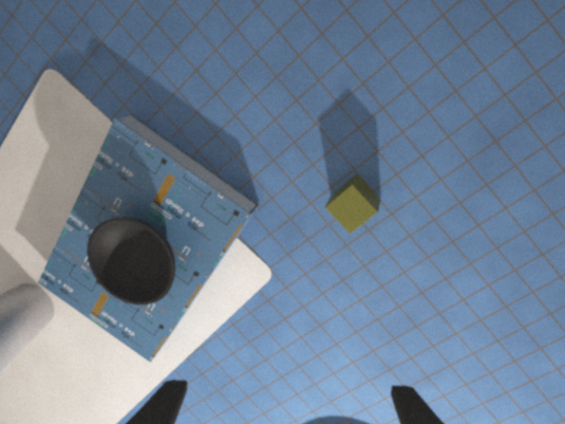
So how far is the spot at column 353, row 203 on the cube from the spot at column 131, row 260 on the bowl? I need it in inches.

8.8 inches

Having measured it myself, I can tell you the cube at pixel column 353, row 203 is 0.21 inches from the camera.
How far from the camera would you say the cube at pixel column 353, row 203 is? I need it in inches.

0.21 inches can't be right. It looks like about 15.9 inches.

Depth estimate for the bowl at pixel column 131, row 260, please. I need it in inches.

18.9 inches

